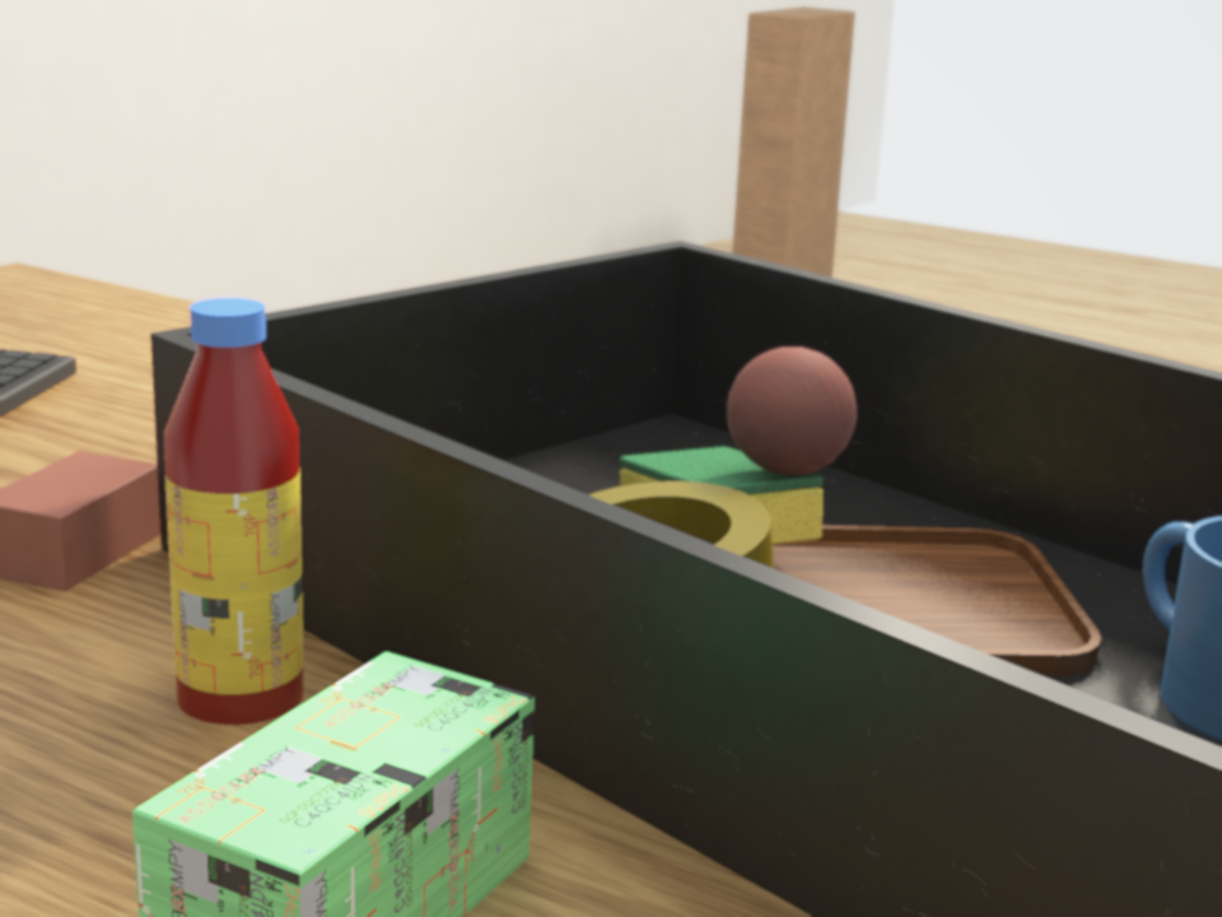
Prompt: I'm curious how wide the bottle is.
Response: Width-wise, the bottle comes in at 5.4 centimeters.

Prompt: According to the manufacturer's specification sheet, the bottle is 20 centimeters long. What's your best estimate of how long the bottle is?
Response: The true length of the bottle, not its pixel size, is 20 centimeters.

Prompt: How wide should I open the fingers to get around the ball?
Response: Edge to edge, the ball spans 7.1 centimeters.

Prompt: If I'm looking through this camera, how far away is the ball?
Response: Seen from the camera, the ball lies at a depth of 92.5 centimeters.

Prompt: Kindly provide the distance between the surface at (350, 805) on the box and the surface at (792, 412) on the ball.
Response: Measured in 3D, the distance from the surface at (350, 805) on the box to the surface at (792, 412) on the ball is 41.2 centimeters.

